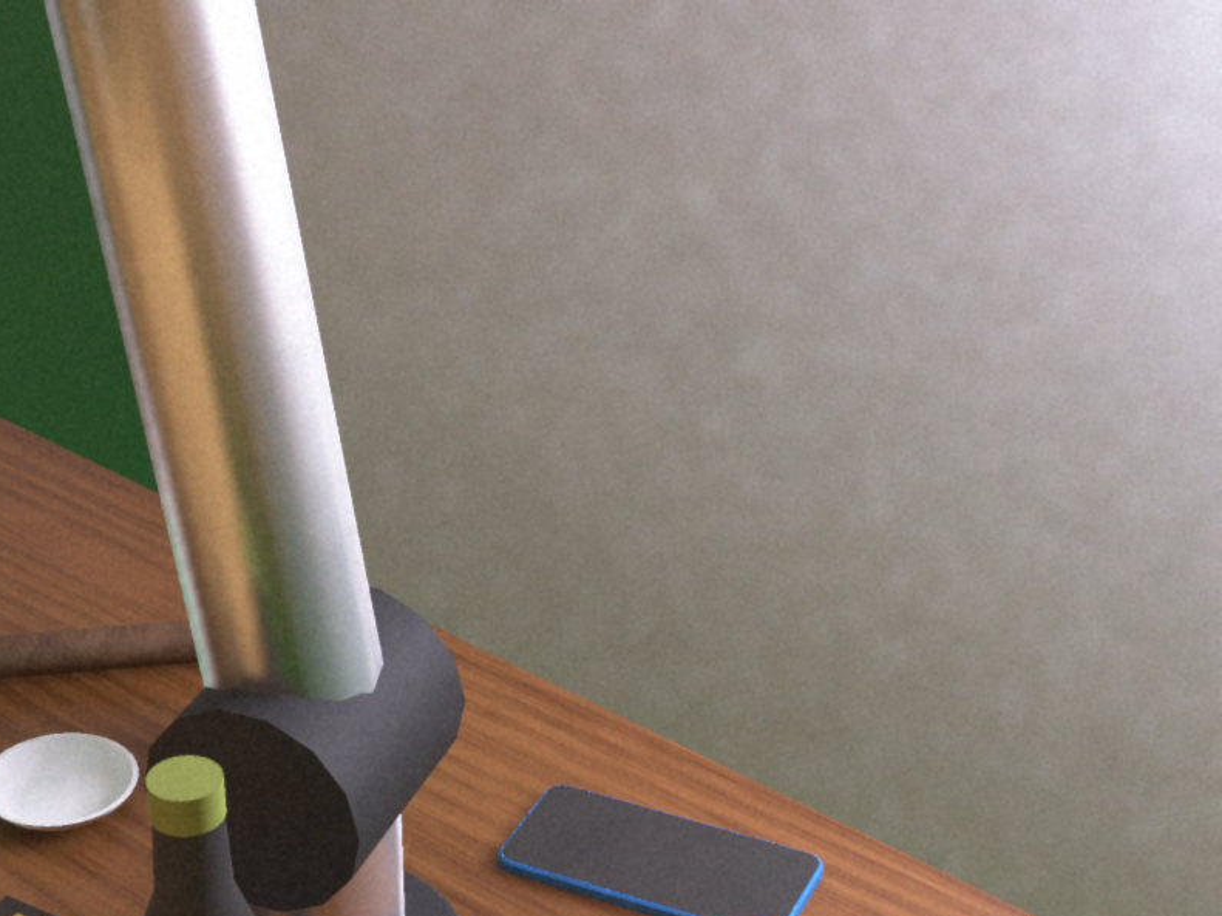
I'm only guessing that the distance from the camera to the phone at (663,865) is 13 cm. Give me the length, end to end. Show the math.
Distance ≈ 129.0 cm
Edges: (519, 824), (804, 906)
Size in the image = √((804 − 519)² + (906 − 824)²) = 297 px
Focal length ≈ 2530 px
True size = distance × size in the image / focal length = 129.0 × 297 / 2530 = 15.1 cm
